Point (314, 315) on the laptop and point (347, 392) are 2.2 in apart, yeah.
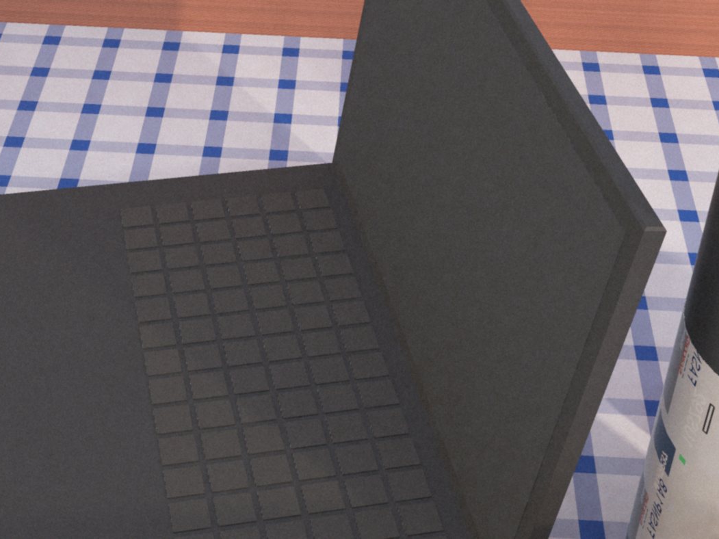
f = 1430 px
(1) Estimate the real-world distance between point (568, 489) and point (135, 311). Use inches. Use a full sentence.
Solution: As the crow flies, point (568, 489) to point (135, 311) is 8.9 in.
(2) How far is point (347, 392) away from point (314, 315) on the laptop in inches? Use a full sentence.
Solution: In the real scene, point (314, 315) on the laptop and point (347, 392) are separated by 2.2 in, point to point.
